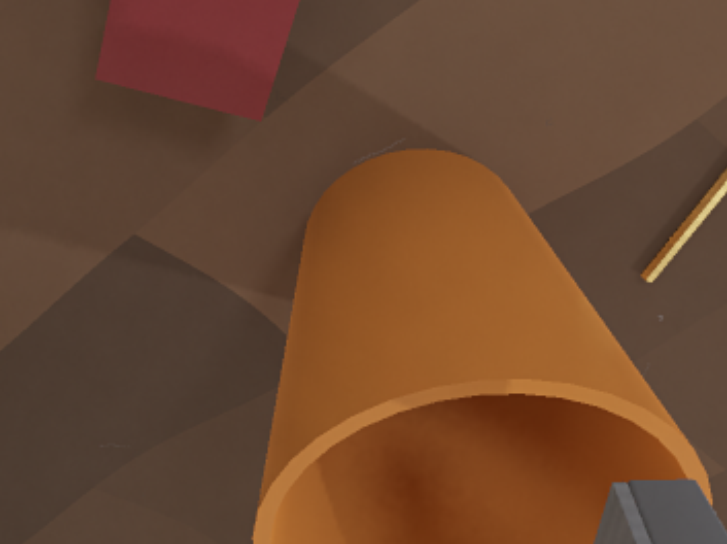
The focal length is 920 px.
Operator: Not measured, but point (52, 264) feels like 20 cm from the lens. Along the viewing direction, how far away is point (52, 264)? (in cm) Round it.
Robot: 23
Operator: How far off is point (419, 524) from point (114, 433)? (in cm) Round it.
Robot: 11
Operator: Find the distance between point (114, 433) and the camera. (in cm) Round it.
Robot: 27
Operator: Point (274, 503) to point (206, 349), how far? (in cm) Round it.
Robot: 10
